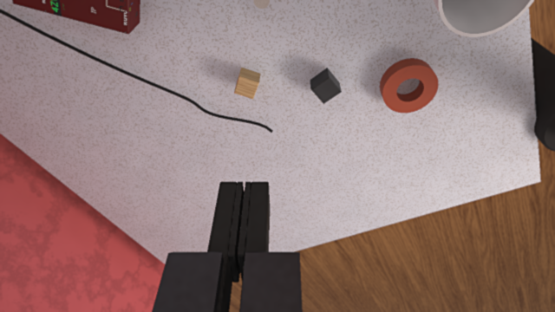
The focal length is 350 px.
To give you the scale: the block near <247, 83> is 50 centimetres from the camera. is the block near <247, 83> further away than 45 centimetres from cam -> yes
